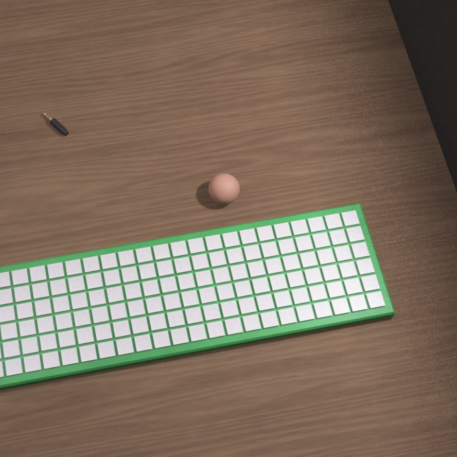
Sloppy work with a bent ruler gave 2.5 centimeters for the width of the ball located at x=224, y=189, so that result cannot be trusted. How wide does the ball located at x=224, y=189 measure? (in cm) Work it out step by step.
Distance ≈ 97.3 cm
Edges: (208, 189), (239, 189)
Size in the image = 239 − 208 = 31 px
Focal length ≈ 900 px
Physical size = distance × size in the image / focal length = 97.3 × 31 / 900 = 3.4 cm
